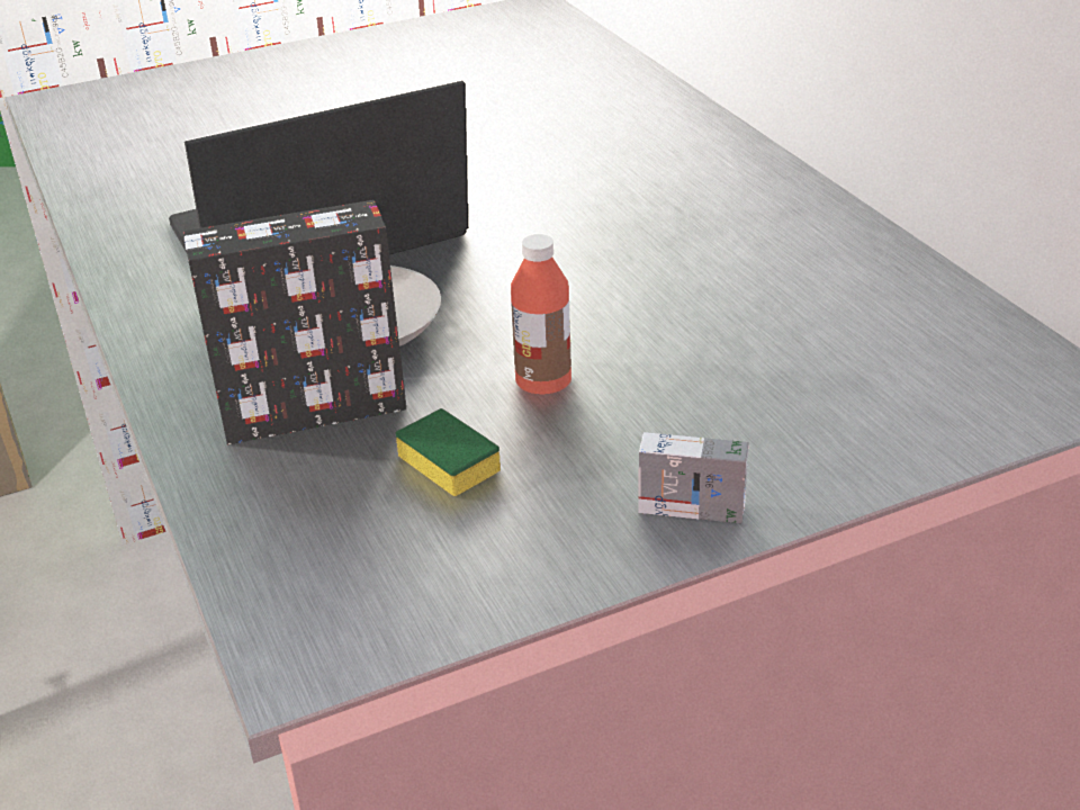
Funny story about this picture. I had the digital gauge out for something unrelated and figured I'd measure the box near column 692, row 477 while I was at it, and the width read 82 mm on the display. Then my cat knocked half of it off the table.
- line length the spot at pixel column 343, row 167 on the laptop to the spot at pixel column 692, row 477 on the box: 524 mm
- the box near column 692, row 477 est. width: 82 mm
